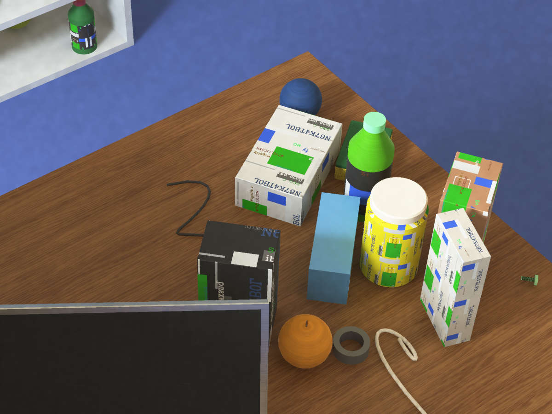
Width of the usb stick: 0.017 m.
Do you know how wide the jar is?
about 0.08 m
